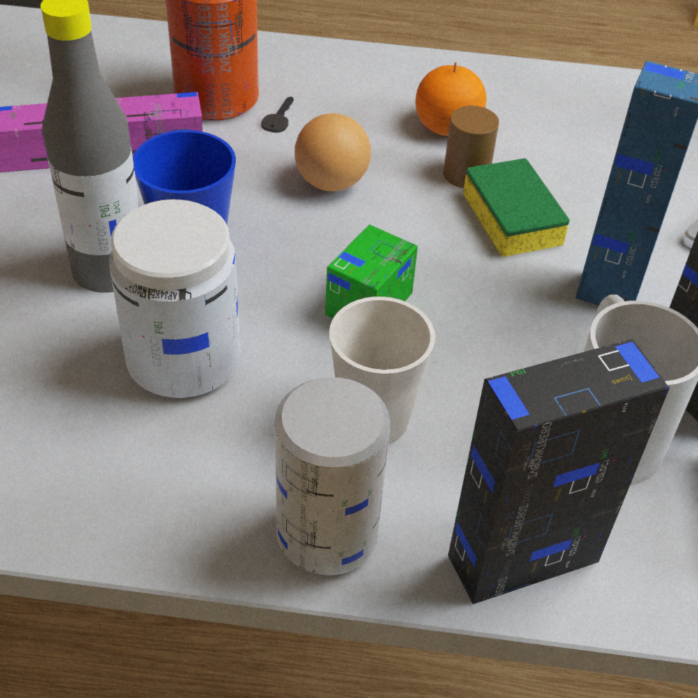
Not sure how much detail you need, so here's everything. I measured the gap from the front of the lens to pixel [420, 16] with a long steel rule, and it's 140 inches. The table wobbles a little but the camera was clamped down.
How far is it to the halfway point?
70 inches

